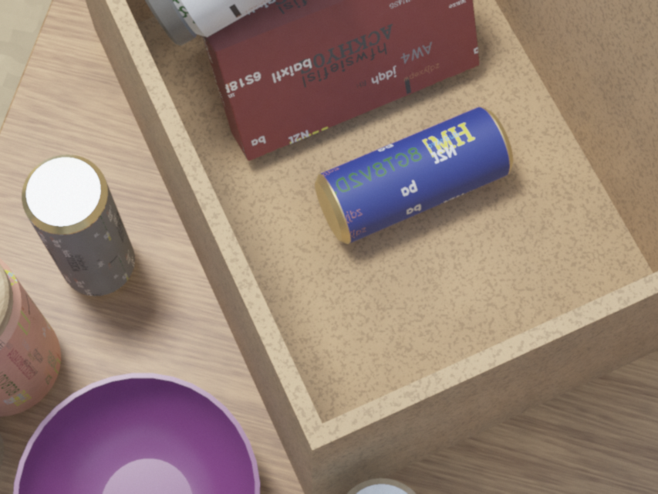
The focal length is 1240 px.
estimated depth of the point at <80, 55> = 93.8 centimeters.
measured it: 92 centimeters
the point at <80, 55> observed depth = 92 centimeters.
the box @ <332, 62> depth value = 84.6 centimeters.
